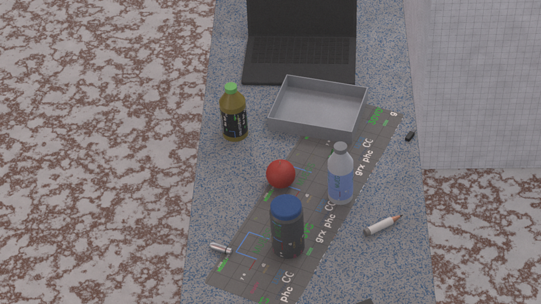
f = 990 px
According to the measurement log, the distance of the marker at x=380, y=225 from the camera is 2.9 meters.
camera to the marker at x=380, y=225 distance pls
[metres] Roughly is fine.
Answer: 2.9 meters
